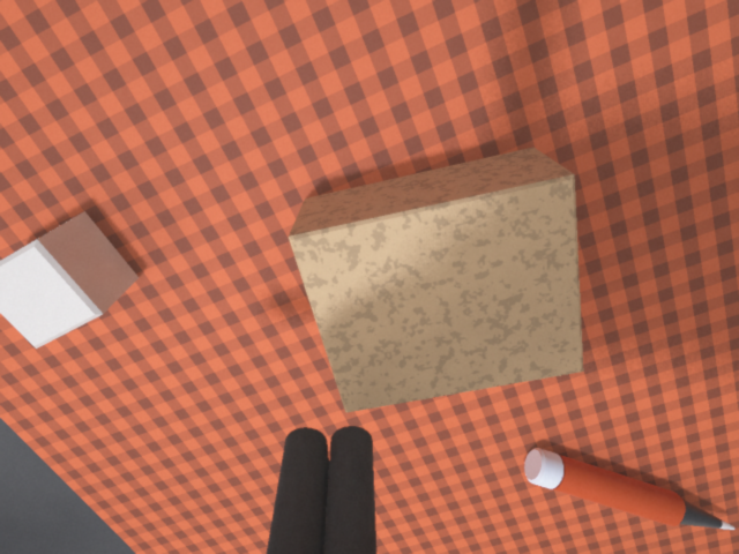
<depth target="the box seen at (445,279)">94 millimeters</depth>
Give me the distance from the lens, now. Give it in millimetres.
94 millimeters
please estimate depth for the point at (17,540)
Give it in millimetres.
About 169 millimeters
